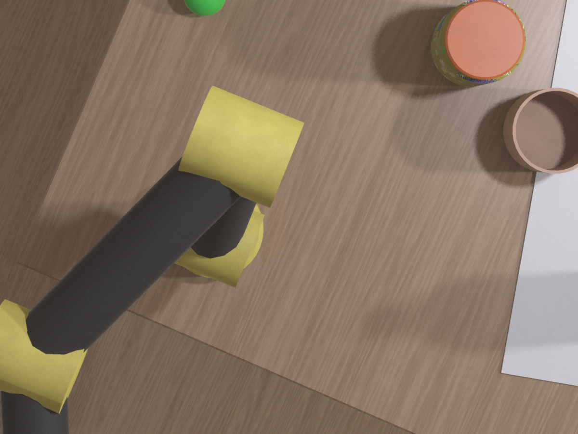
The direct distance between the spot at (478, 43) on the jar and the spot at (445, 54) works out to 4cm.
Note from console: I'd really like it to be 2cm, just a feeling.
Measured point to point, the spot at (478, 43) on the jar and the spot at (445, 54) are 4cm apart.
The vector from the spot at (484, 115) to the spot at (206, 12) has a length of 30cm.
